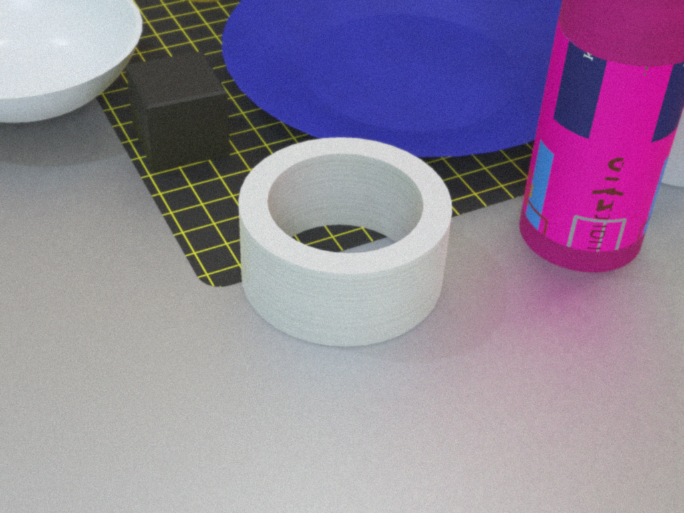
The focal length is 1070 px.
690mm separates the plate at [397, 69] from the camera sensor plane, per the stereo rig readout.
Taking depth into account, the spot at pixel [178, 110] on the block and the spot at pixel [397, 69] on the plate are 168mm apart.
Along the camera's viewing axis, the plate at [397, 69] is 690mm out.
